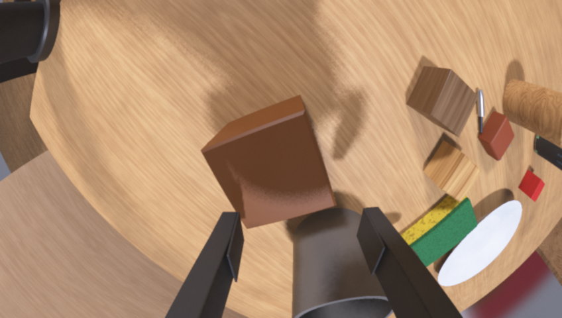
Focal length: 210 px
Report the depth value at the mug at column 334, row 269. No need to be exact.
5 inches.
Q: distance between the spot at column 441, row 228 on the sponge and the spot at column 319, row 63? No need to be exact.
8 inches.
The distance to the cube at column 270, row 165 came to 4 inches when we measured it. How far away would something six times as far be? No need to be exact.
24 inches.
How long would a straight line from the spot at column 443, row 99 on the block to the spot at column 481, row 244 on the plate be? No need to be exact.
11 inches.
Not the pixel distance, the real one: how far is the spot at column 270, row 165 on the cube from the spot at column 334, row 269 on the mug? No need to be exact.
3 inches.
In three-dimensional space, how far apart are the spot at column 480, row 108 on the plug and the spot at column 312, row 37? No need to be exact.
6 inches.
